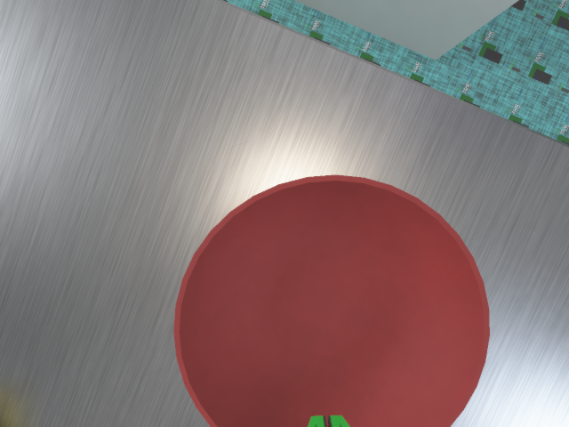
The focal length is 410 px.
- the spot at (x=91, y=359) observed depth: 268 mm
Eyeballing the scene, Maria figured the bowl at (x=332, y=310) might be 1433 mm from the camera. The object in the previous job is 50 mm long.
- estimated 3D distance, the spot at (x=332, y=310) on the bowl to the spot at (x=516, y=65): 1185 mm
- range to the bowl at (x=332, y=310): 260 mm
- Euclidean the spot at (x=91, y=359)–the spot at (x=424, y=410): 210 mm
